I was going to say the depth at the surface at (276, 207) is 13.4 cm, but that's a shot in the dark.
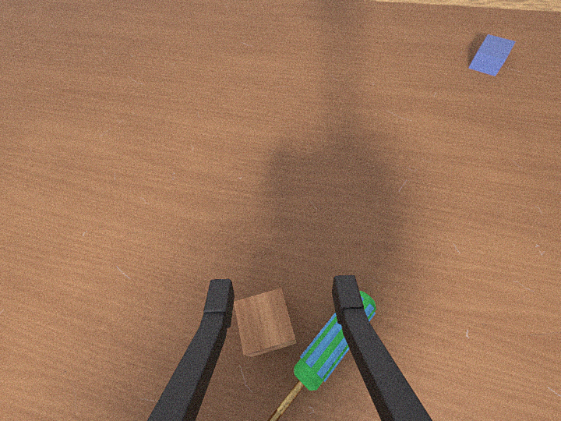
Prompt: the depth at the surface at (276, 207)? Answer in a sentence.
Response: It's about 25.6 cm away.

